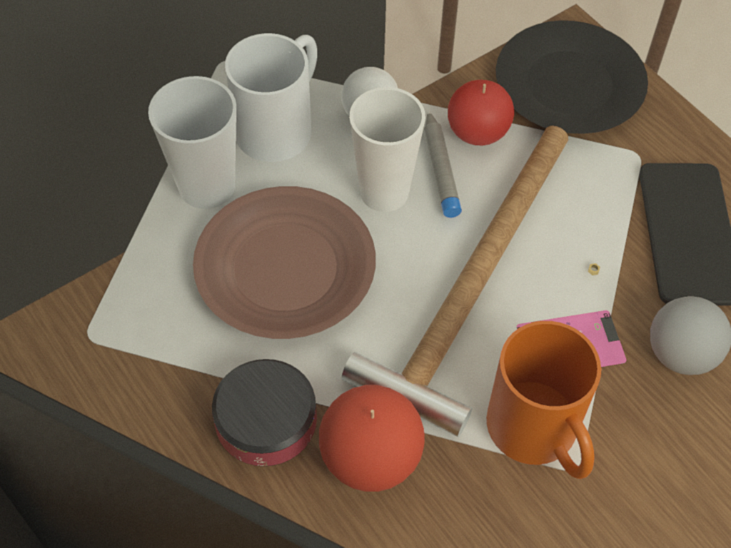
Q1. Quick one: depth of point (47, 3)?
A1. 1217 millimeters

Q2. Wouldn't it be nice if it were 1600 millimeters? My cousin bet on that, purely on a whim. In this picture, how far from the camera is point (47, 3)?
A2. 1217 millimeters

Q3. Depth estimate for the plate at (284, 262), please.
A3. 1007 millimeters

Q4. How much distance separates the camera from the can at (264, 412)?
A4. 892 millimeters

